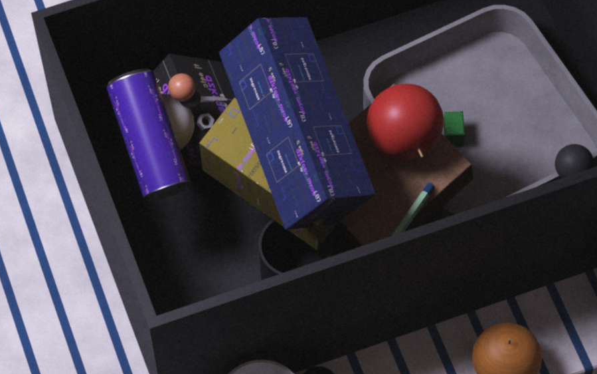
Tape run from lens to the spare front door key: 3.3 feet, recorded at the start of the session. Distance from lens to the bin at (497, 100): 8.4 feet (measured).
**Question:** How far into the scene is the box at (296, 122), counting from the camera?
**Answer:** Depth: 7.4 feet.

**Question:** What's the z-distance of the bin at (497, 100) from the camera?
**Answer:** The depth is 8.4 feet.

